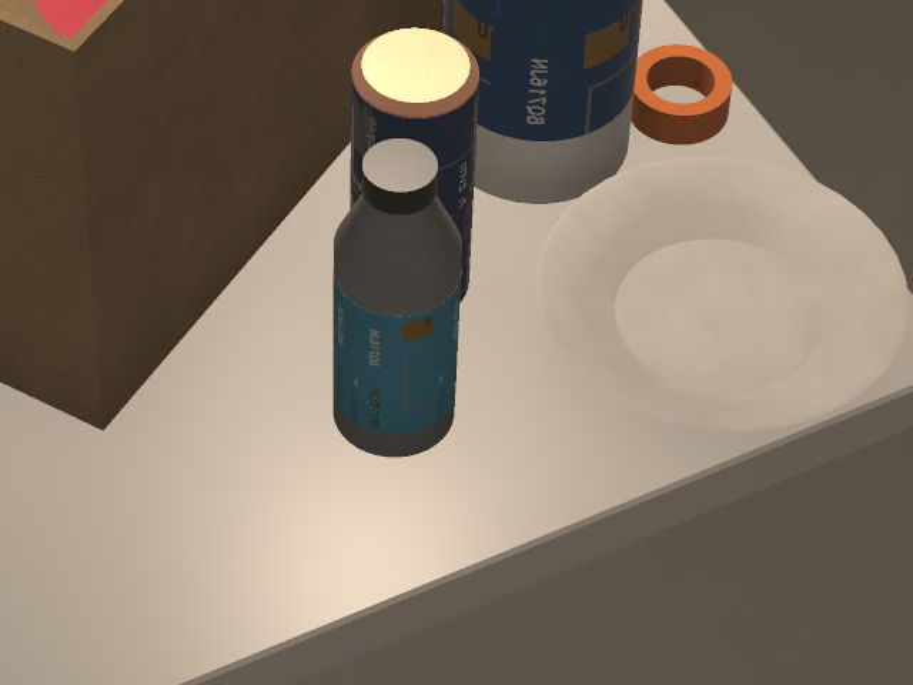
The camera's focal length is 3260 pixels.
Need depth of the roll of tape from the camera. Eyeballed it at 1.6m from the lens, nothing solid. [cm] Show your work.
Actual size ≈ 4.4 cm
Edges: (634, 90), (729, 100)
Apparent size = √((729 - 634)² + (100 - 90)²) = 96 px
Distance = focal length × actual size / apparent size = 3260 × 4.4 / 96 = 149.4 cm
